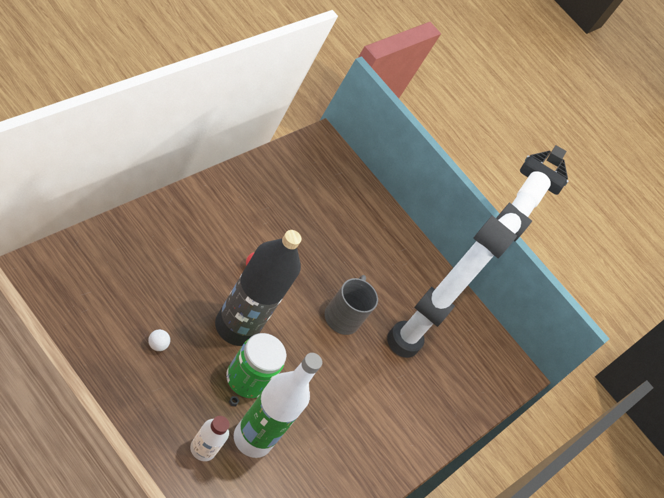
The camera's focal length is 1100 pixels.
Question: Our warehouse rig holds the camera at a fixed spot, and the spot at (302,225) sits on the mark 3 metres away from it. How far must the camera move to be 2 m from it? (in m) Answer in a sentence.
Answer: It works out to 1 m.

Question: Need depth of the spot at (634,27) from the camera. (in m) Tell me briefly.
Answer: 6.45 m.

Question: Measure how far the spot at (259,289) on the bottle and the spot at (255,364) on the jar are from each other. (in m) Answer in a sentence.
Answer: It comes to 0.17 m.

